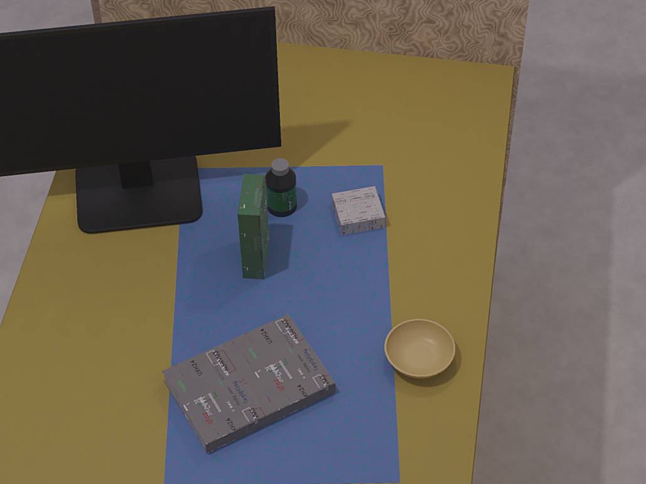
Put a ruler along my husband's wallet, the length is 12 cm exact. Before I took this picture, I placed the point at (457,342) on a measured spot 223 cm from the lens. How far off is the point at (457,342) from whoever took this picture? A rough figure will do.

The depth is 223 cm.

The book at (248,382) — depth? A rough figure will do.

That's 216 cm.

